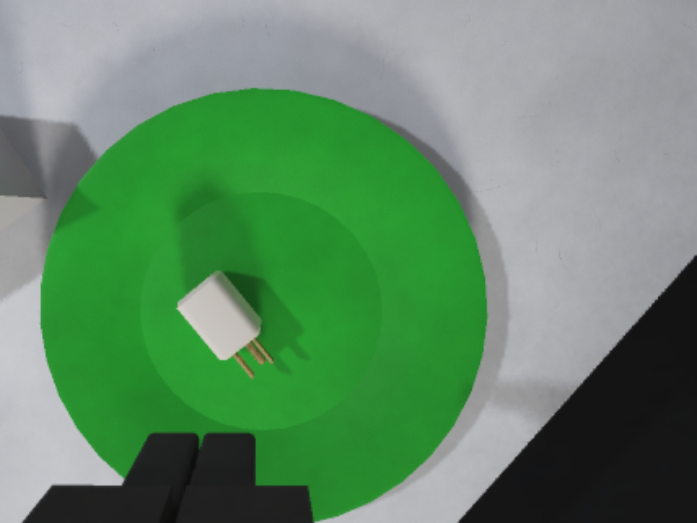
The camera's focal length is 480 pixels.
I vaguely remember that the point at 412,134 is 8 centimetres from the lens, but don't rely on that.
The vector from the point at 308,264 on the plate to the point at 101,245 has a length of 11 centimetres.
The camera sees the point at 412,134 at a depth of 27 centimetres.
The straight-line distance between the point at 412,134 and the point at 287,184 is 7 centimetres.
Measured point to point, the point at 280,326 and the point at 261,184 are 8 centimetres apart.
